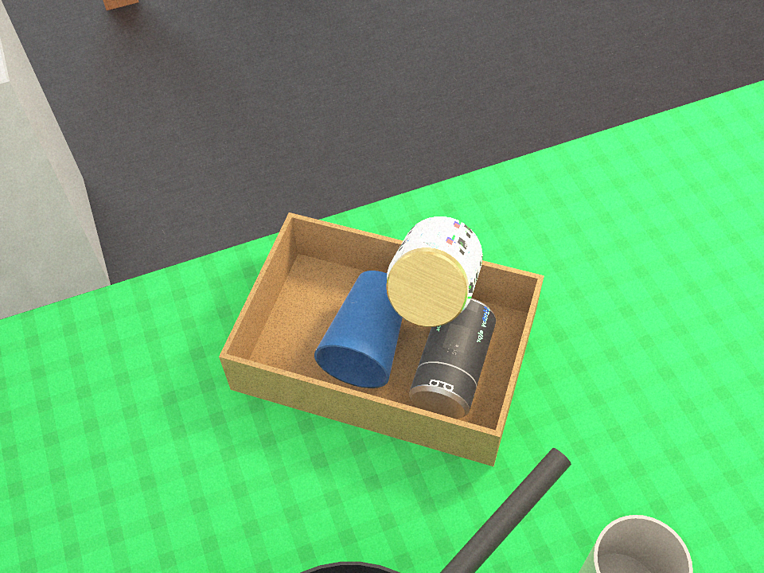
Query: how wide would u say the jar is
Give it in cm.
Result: 8.5 centimeters.
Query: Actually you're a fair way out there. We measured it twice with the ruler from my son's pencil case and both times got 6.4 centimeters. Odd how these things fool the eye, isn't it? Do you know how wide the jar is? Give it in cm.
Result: 6.4 centimeters.
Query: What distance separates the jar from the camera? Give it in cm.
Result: 65.8 centimeters.
